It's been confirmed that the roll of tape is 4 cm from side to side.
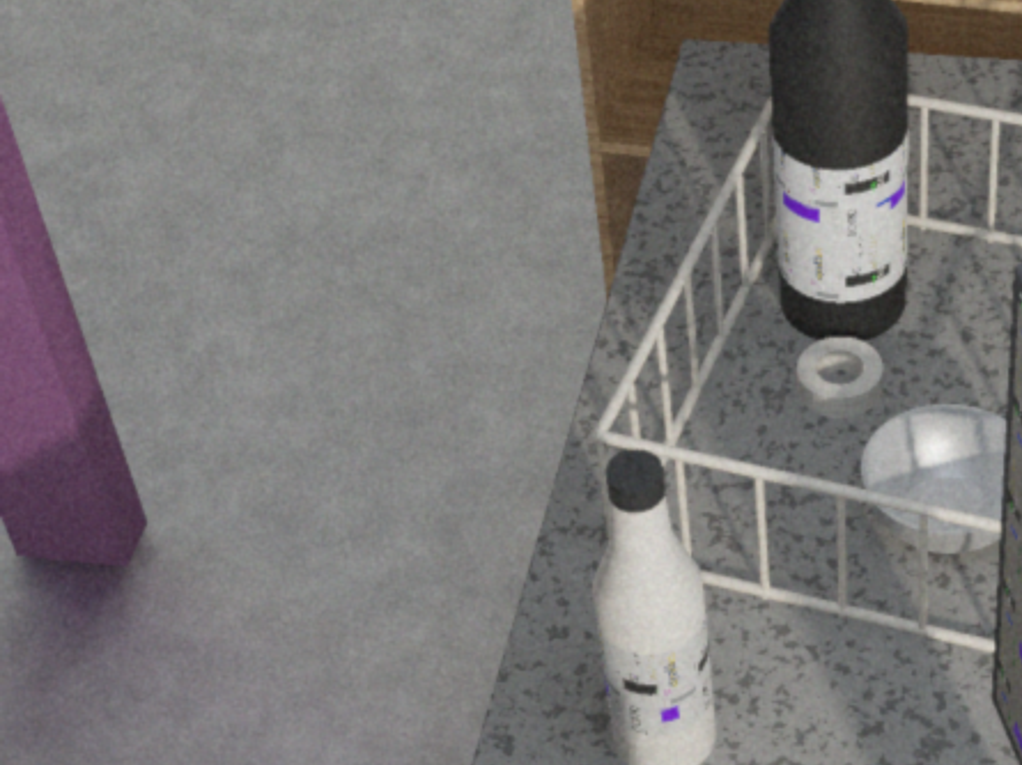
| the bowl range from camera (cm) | 108 |
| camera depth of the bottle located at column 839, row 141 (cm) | 106 |
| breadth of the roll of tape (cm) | 4 |
